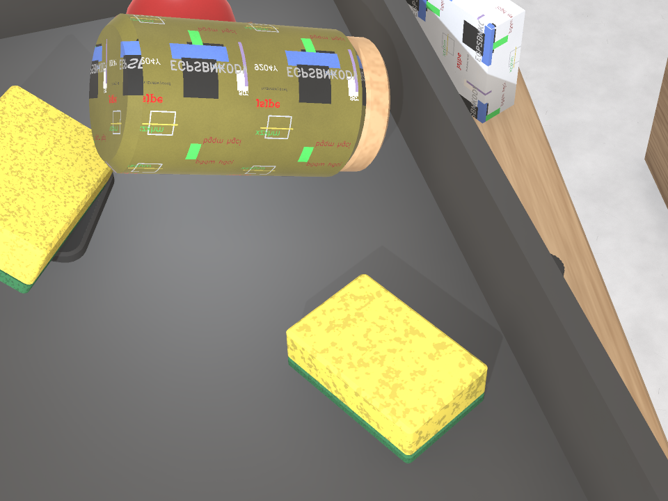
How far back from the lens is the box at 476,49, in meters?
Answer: 0.747 metres
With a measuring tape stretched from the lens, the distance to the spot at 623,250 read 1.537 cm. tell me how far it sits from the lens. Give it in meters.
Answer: I think there's been a mix-up: it looks like 1.537 metres, not 1.537 cm.
